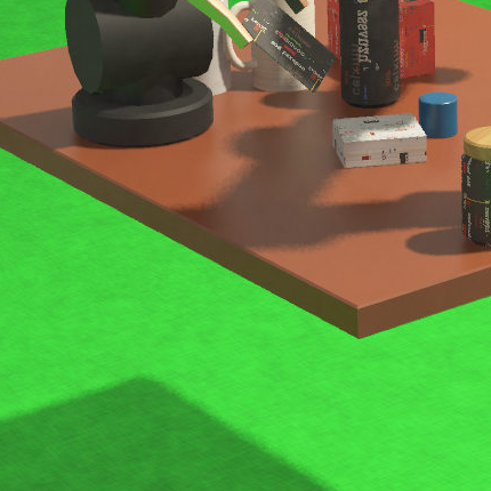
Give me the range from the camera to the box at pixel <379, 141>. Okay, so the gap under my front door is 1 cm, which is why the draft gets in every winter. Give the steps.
Real size ≈ 9.0 cm
Opposite edges: (334, 144), (426, 137)
Size in the image = √((426 - 334)² + (144 - 137)²) = 92 px
Focal length ≈ 2250 px
Distance = focal length × real size / size in the image = 2250 × 9.0 / 92 = 220.1 cm
